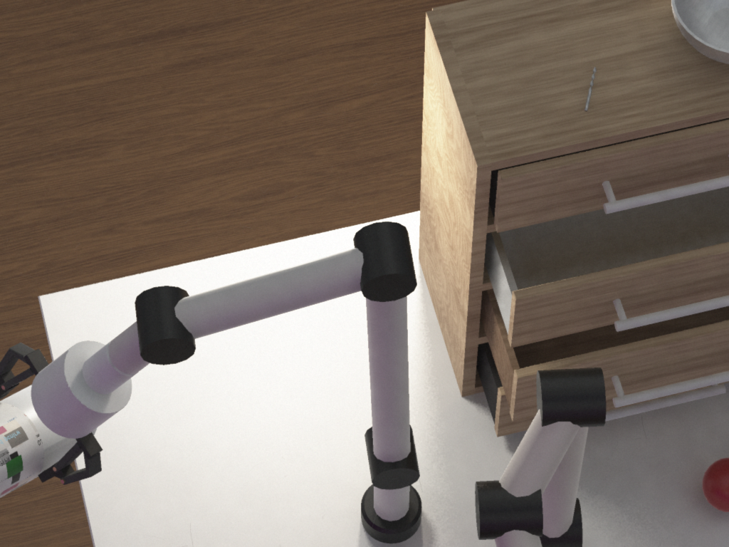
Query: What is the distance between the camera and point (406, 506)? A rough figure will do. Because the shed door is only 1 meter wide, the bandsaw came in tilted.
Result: 2.9 meters
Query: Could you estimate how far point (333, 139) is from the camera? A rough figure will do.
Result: 4.2 meters
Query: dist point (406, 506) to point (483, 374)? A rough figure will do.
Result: 0.2 meters
